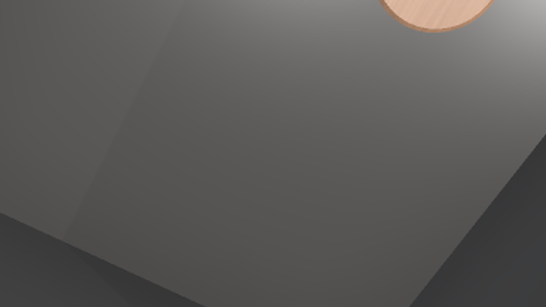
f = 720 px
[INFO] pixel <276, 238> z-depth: 259 mm
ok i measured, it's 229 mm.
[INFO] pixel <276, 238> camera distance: 229 mm
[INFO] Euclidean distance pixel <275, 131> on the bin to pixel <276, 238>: 37 mm
